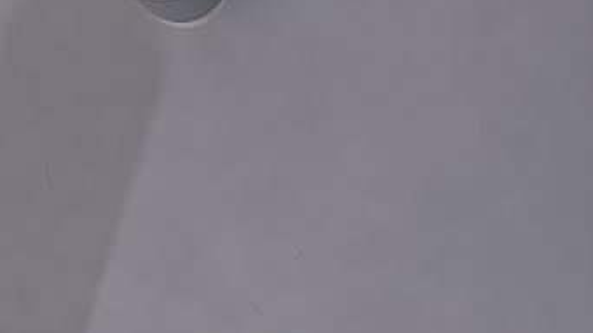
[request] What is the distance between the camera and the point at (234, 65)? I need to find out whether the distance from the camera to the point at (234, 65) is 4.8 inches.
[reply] 9.4 inches
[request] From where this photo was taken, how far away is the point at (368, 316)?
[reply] 10.4 inches
